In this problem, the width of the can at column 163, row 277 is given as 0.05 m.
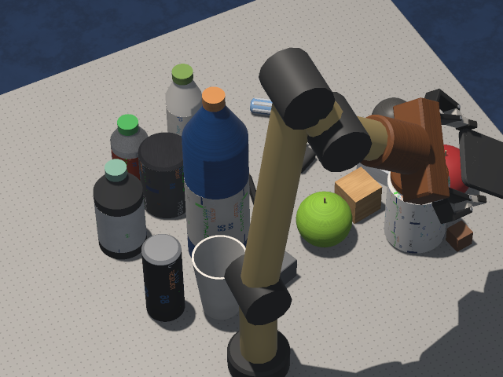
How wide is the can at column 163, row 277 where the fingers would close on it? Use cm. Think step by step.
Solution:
Real span ≈ 5.0 cm (your figure)
No estimate is needed, so the answer is 5.0 cm.
